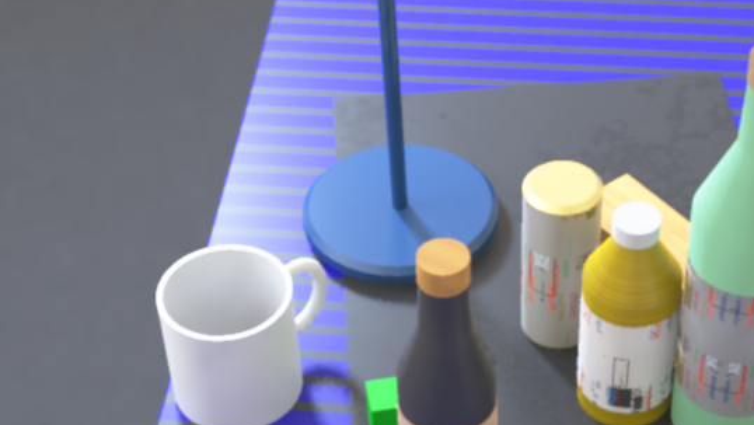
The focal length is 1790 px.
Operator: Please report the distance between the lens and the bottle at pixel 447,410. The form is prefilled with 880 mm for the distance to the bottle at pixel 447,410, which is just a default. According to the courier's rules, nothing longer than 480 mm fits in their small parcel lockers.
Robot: 1036 mm.
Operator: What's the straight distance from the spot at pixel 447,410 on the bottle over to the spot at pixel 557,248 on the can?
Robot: 193 mm.
